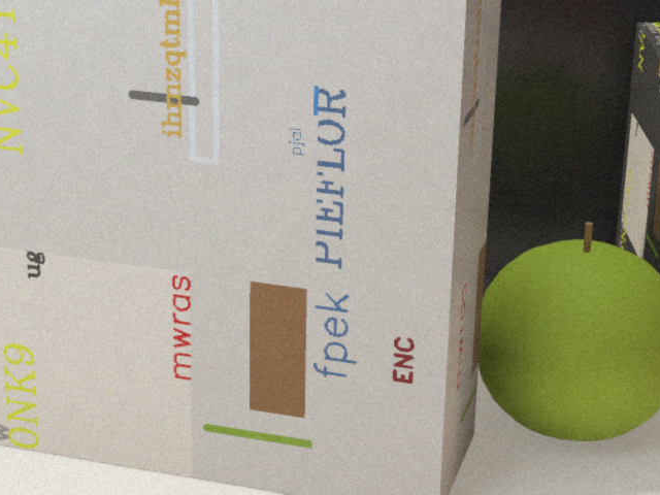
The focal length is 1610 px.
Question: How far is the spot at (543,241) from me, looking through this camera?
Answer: 26.1 inches

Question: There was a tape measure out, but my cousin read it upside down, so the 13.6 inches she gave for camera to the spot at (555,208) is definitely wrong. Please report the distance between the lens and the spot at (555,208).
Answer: 25.9 inches

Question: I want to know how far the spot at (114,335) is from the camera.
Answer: 20.6 inches

